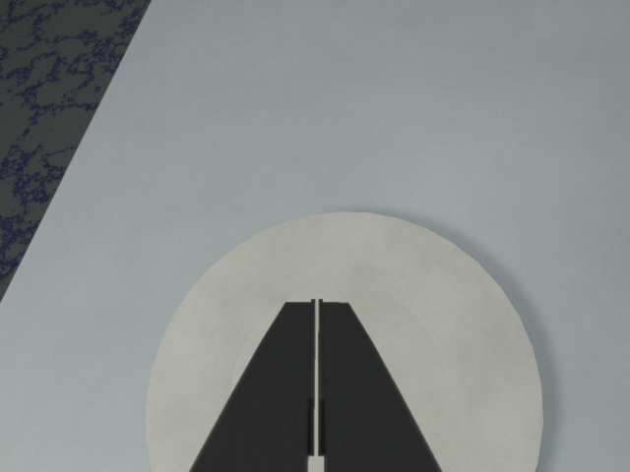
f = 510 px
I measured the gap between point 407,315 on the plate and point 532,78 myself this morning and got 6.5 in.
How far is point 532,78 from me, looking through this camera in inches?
11.6
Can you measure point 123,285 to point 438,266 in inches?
6.6
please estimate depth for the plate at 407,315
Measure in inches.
9.3
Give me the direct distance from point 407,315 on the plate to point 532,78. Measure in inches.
6.5
